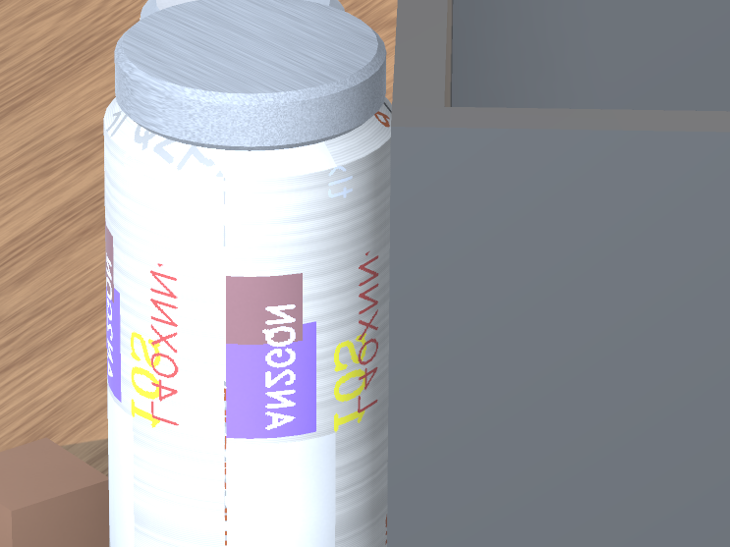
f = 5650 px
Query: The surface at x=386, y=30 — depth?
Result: ~1791 mm.
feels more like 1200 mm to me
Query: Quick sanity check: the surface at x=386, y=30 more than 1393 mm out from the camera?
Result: Yep.
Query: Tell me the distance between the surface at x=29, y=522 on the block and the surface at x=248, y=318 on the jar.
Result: ~95 mm.
